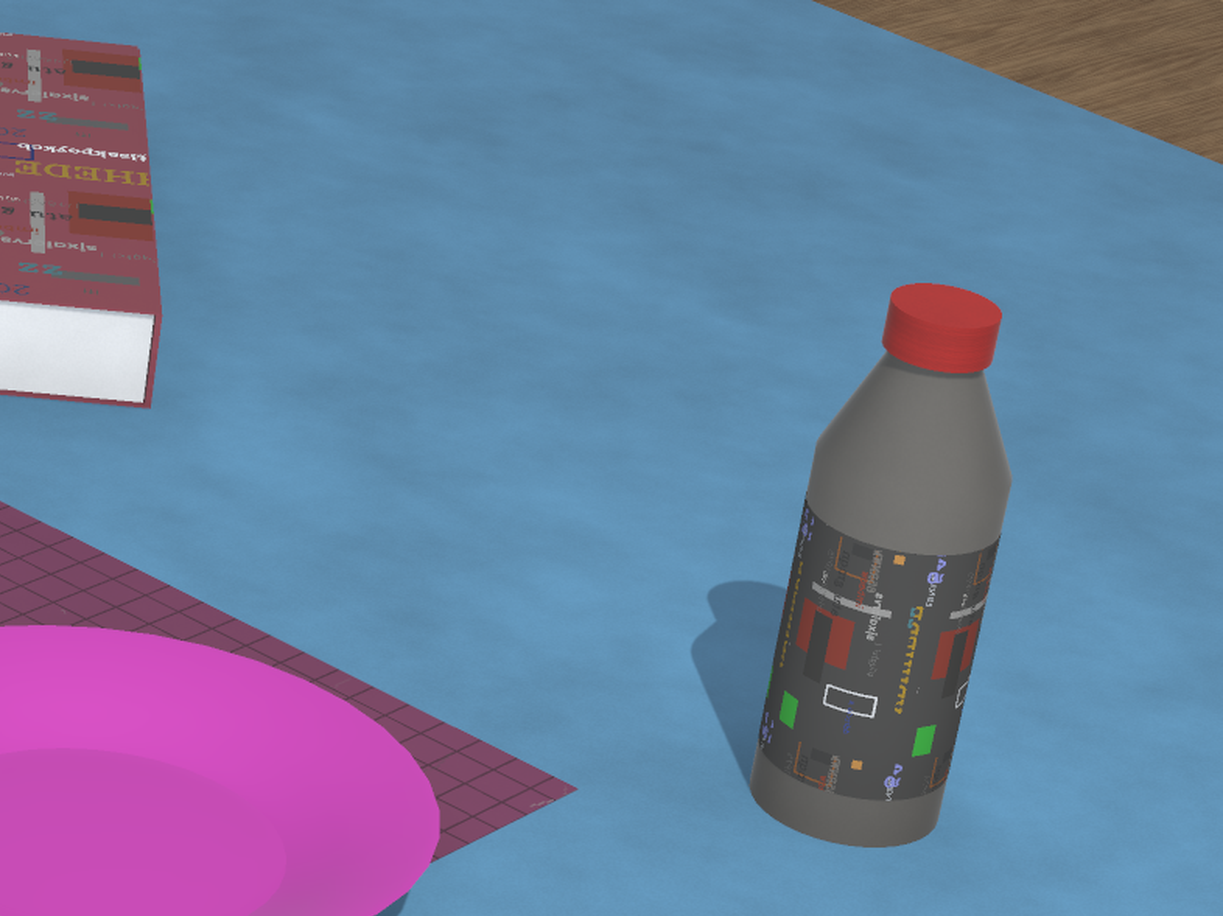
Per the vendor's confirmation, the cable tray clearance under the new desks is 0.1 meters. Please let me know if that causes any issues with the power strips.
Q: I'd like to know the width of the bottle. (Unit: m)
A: About 0.05 meters
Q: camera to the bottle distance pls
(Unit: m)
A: About 1.23 meters
